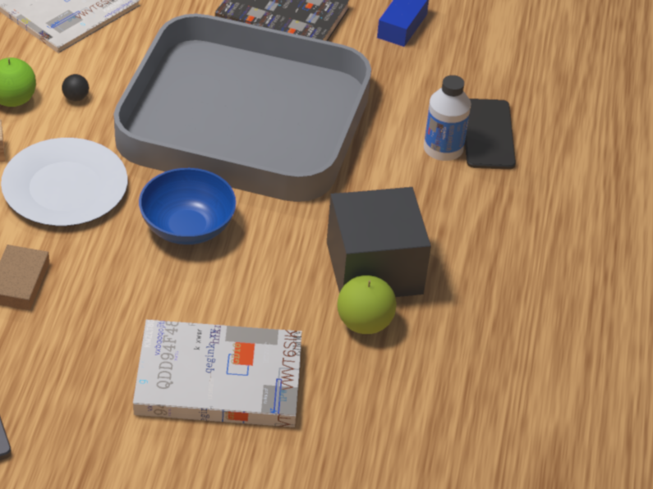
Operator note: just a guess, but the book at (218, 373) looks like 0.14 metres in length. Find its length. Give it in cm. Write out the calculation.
Distance from the camera ≈ 201.4 cm
Edges: (139, 367), (297, 379)
Size in the image = √((297 - 139)² + (379 - 367)²) = 158 px
Focal length ≈ 1650 px
Real size = distance from the camera × size in the image / focal length = 201.4 × 158 / 1650 = 19.3 cm
